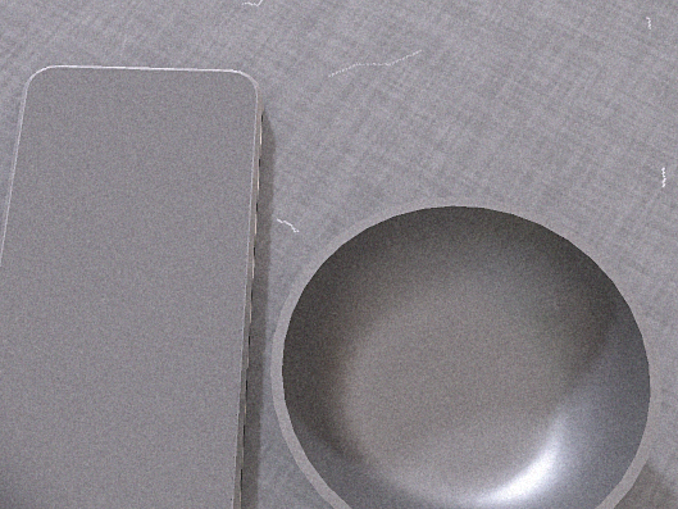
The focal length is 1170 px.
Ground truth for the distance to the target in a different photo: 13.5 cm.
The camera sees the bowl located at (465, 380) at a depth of 33 cm.
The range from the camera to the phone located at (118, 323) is 33.1 cm.
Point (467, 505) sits 31.2 cm from the camera.
